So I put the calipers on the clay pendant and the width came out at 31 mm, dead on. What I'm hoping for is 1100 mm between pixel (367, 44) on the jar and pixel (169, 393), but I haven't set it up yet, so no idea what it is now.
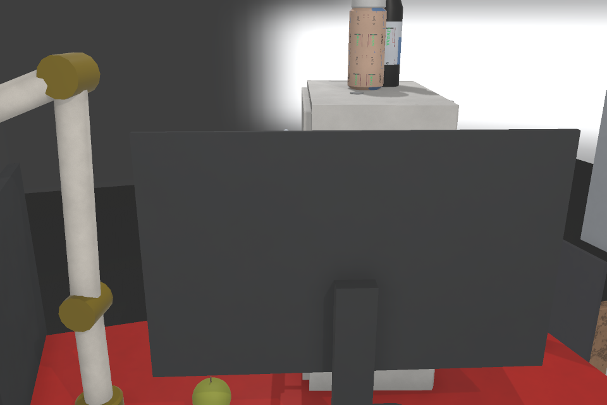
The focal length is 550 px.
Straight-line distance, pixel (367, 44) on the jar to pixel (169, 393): 686 mm.
